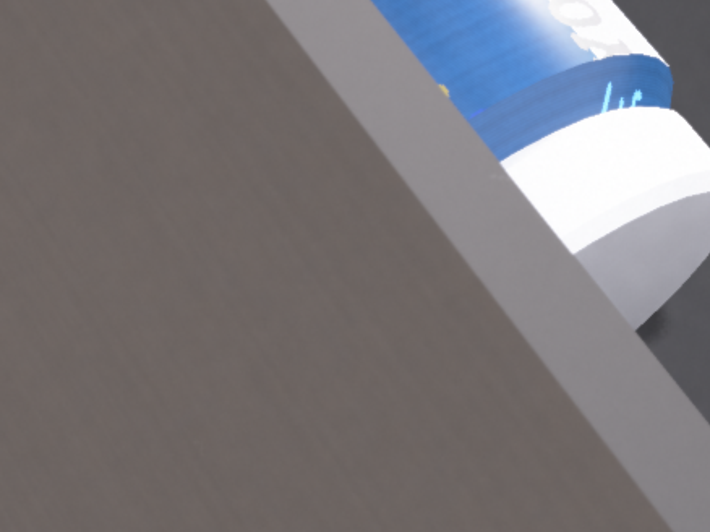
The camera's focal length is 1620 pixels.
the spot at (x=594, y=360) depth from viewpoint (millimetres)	123
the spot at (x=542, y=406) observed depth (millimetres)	123
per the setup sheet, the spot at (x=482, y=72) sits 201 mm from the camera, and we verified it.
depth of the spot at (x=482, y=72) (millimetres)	201
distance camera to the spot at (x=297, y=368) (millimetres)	145
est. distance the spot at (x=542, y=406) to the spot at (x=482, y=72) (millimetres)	86
